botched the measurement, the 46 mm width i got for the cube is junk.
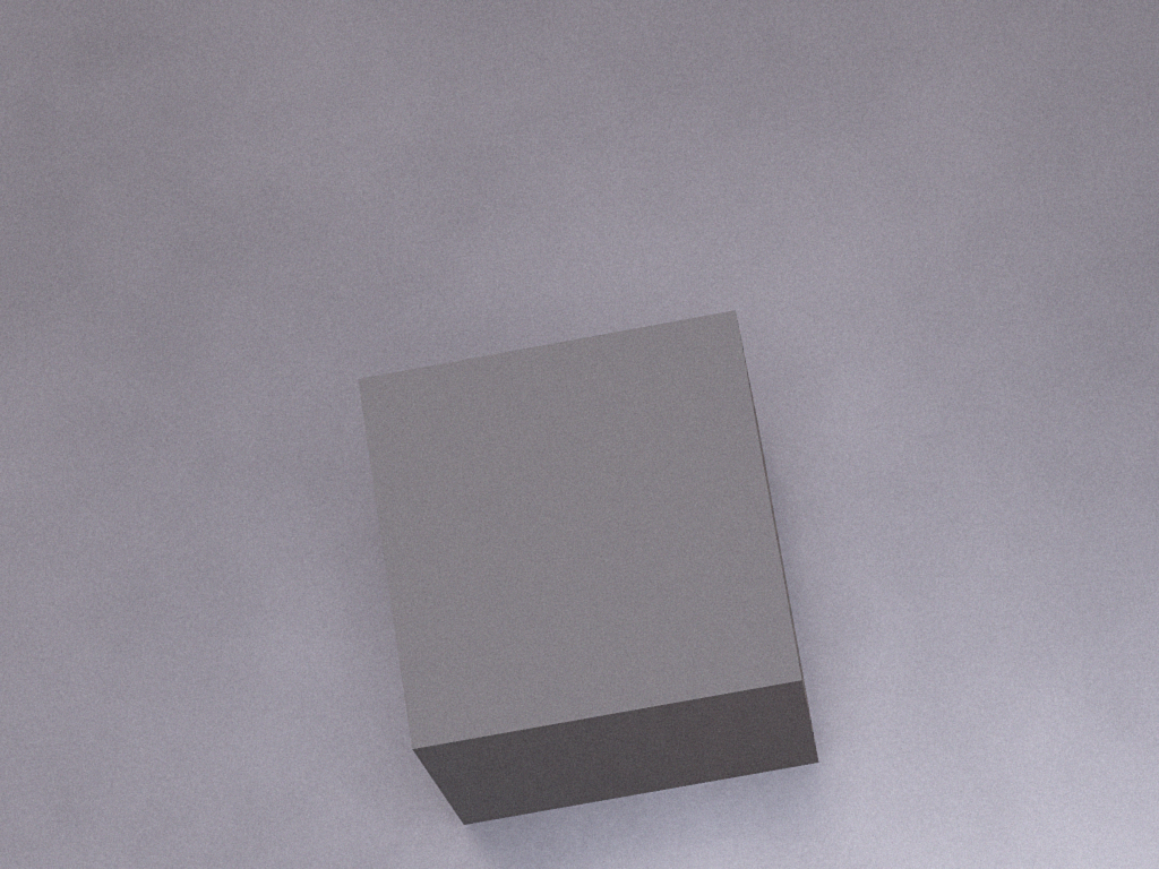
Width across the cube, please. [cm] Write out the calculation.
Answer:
Distance from the camera ≈ 59.7 cm
Endpoints: (392, 605), (777, 536)
Size in the image = √((777 - 392)² + (605 - 536)²) = 391 px
Focal length ≈ 3840 px
True size = distance from the camera × size in the image / focal length = 59.7 × 391 / 3840 = 6.1 cm
